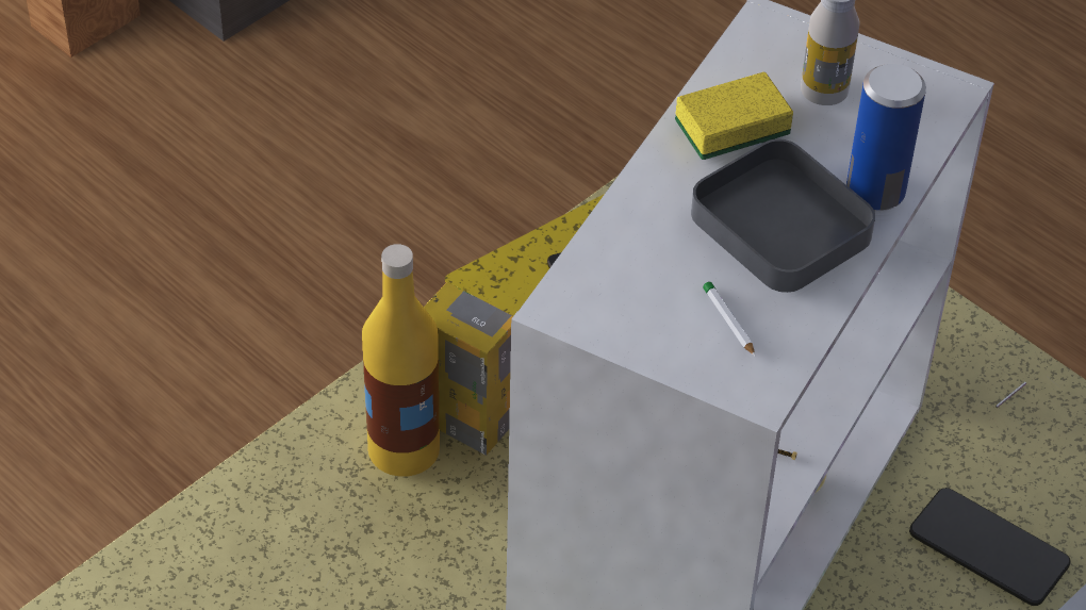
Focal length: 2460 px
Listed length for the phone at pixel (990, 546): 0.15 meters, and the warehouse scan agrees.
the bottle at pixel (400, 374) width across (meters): 0.07
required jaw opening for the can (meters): 0.05
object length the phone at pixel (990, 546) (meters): 0.15
